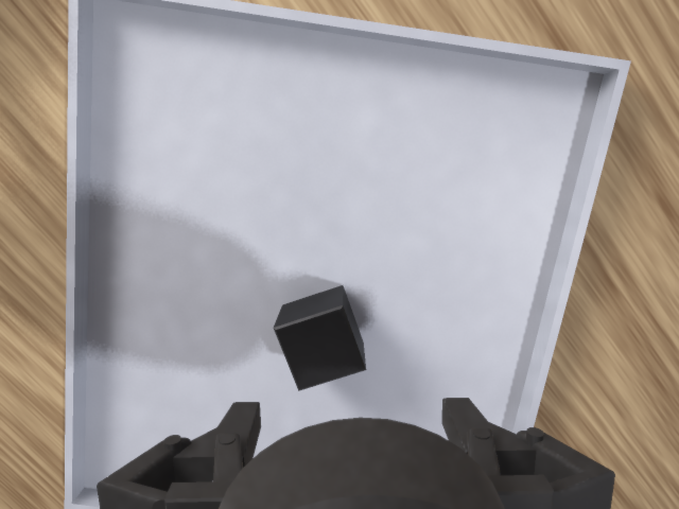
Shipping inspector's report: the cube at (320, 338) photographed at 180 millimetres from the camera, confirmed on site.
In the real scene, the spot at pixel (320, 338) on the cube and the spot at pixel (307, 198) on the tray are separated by 60 millimetres, point to point.
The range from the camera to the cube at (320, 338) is 180 millimetres.
